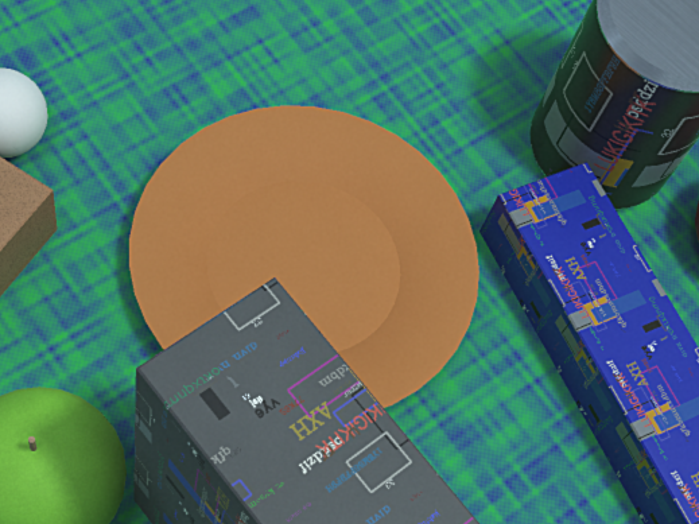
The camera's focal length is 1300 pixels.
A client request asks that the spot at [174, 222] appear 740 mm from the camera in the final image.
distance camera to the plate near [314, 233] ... 609 mm.
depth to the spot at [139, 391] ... 425 mm.
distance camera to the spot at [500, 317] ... 609 mm.
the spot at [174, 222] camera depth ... 592 mm.
